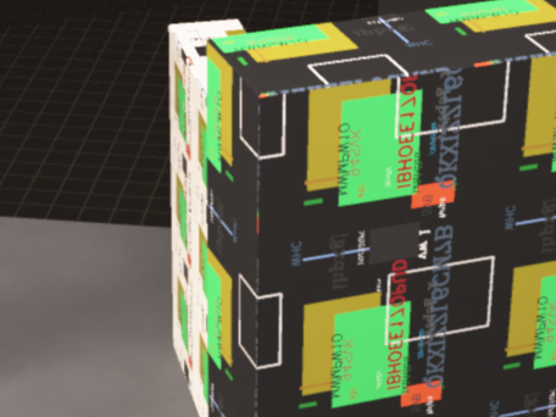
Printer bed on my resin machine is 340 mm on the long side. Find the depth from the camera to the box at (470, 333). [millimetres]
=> 701 millimetres
